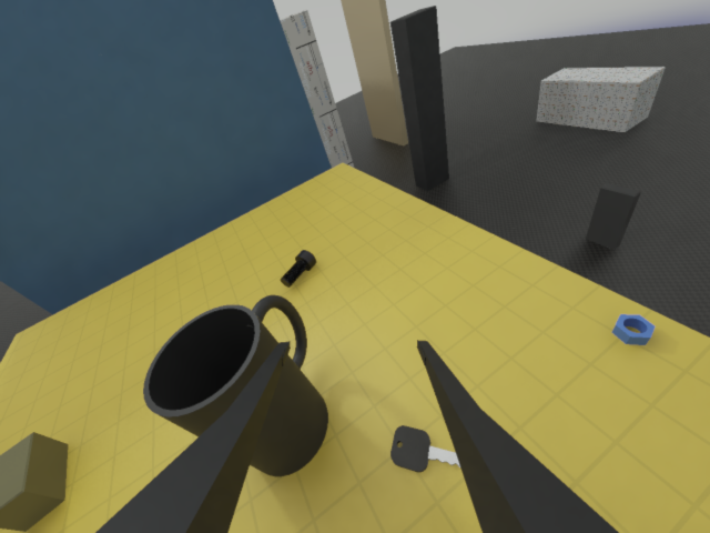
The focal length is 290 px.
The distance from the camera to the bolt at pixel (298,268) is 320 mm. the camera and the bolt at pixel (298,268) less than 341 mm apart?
Yes
